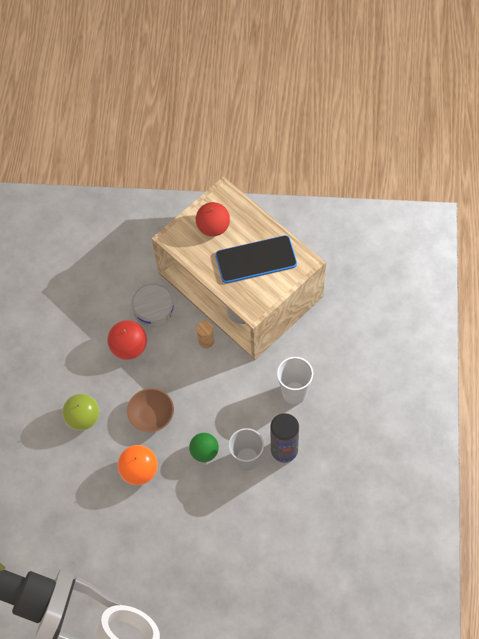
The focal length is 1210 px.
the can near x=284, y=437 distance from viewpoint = 2.22 m
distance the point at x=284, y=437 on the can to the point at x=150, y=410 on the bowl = 0.31 m
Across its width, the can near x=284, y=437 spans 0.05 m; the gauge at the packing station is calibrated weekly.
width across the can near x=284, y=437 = 0.05 m
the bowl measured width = 0.09 m
